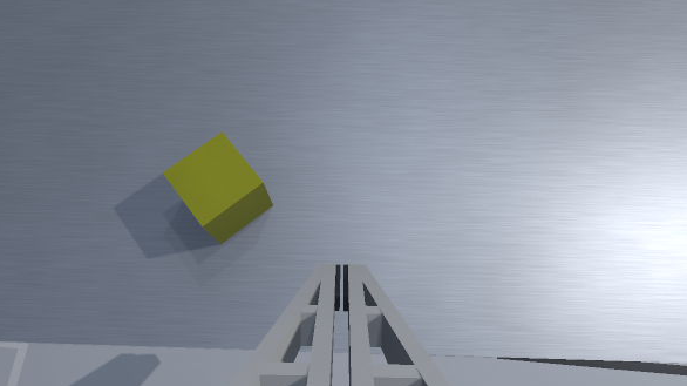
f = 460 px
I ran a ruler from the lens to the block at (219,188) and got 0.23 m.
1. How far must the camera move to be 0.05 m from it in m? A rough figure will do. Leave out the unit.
0.18
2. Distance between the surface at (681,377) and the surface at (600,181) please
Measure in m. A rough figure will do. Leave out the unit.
0.11
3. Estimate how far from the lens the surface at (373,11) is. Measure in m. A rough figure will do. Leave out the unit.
0.31
